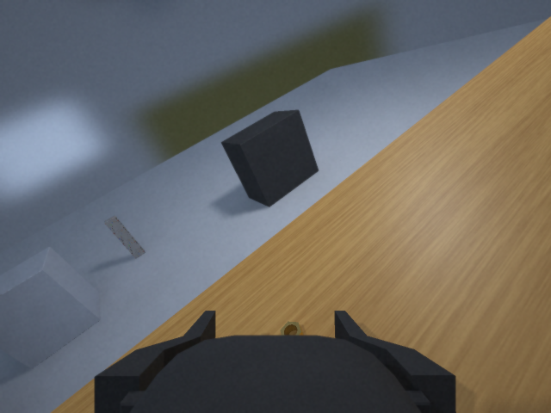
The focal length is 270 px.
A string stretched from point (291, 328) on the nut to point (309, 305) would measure 2.1 cm.
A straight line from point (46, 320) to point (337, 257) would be 173.2 cm long.
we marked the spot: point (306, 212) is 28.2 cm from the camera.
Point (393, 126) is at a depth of 213.5 cm.
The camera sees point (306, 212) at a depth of 28.2 cm.
